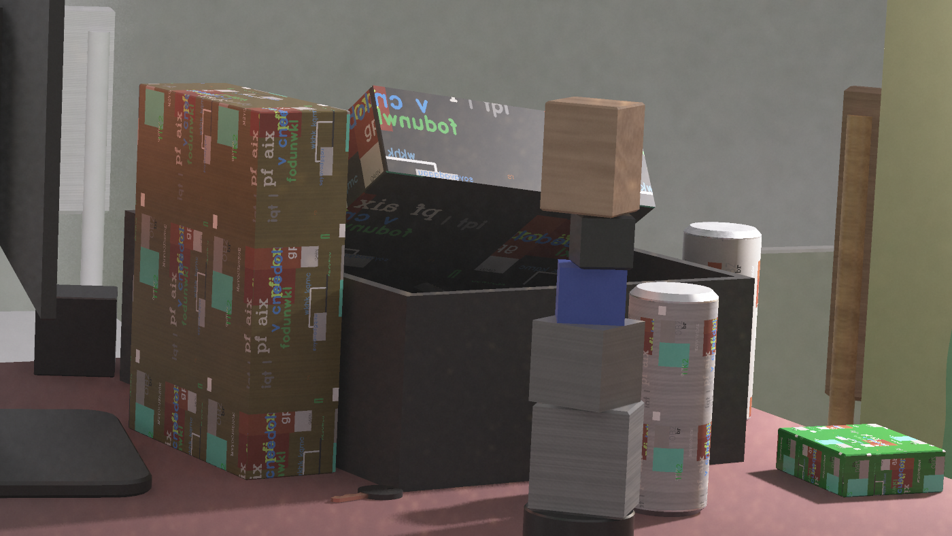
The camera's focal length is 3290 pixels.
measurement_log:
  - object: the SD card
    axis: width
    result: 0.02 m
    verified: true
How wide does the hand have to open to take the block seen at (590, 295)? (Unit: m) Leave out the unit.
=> 0.03
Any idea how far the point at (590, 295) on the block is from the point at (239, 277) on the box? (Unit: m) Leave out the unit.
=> 0.42
